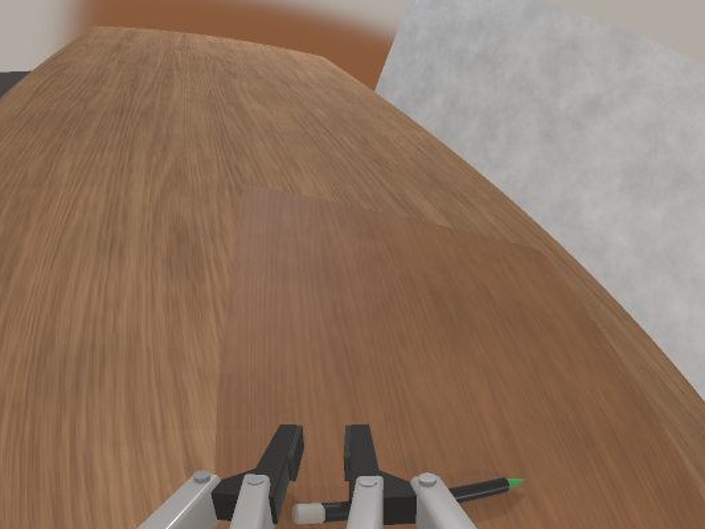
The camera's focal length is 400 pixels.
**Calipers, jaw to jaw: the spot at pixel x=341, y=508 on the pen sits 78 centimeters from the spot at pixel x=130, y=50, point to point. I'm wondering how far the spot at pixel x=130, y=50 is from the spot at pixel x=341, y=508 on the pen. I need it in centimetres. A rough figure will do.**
78 centimeters.

